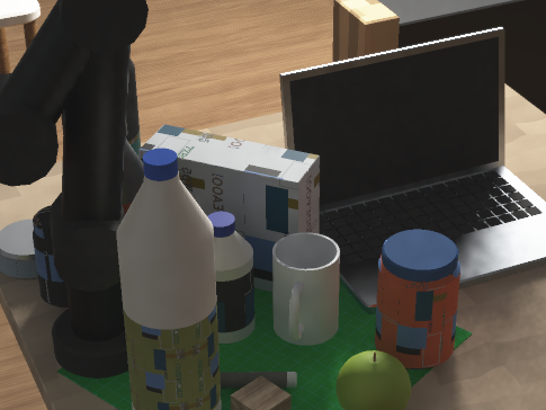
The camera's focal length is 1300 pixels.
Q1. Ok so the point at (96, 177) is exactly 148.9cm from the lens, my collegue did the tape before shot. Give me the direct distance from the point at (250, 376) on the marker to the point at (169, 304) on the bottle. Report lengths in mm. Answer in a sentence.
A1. The segment joining the point at (250, 376) on the marker and the point at (169, 304) on the bottle has a length of 245 millimeters.

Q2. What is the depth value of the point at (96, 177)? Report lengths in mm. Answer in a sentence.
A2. Measured from the camera, the point at (96, 177) is 1489 millimeters away.

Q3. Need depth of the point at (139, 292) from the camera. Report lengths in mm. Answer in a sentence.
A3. The distance from the camera to the point at (139, 292) is 1383 millimeters.

